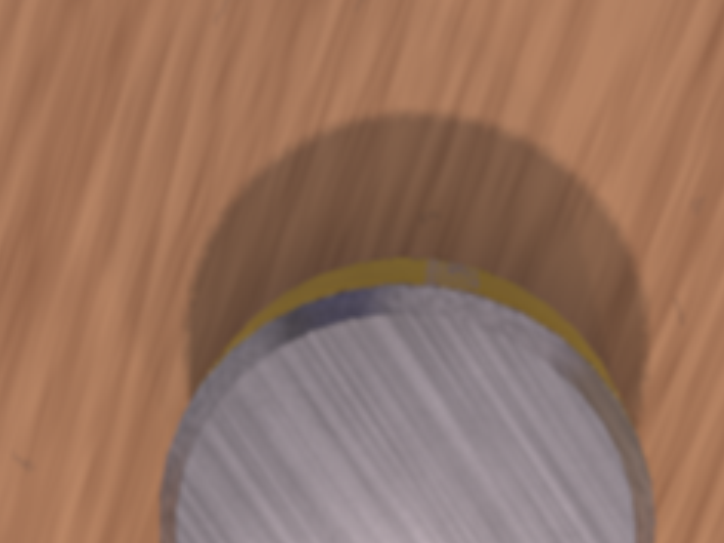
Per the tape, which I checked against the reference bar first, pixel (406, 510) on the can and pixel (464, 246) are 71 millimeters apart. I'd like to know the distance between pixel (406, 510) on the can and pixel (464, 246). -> 71 millimeters
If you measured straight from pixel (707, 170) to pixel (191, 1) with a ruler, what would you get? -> 133 millimeters
